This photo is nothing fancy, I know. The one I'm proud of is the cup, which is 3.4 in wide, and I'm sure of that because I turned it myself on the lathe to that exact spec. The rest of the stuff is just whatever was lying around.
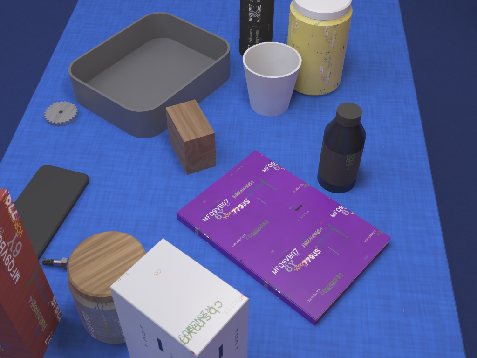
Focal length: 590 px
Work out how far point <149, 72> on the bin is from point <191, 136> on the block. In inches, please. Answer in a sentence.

A string stretched from point <149, 72> on the bin to point <191, 136> on the block would measure 10.7 in.

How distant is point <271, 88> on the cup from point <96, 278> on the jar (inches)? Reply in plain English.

Straight-line distance, point <96, 278> on the jar to point <271, 88> on the cup: 17.9 in.

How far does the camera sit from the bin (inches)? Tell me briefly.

Measured from the camera, the bin is 43.7 in away.

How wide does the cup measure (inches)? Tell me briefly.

The width across the cup works out to 3.4 in.

